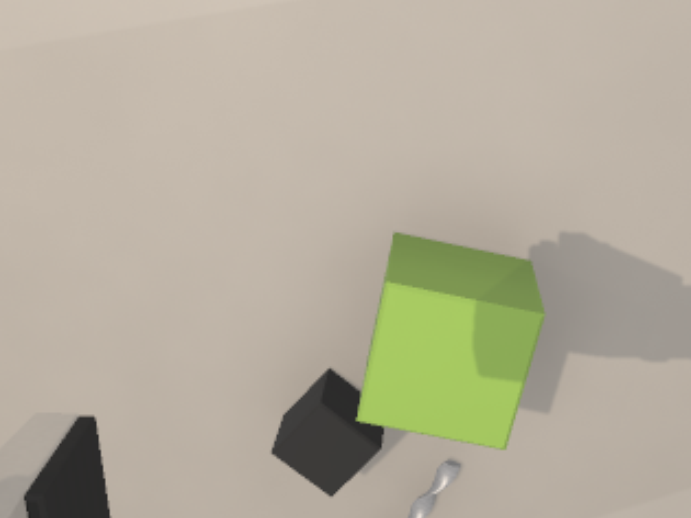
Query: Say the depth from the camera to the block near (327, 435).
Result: about 320 millimeters
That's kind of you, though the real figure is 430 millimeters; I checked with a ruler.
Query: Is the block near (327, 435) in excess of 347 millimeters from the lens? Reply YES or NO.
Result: YES
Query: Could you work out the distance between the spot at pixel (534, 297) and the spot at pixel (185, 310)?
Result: about 179 millimeters
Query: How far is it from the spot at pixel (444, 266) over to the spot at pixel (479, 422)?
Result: about 71 millimeters
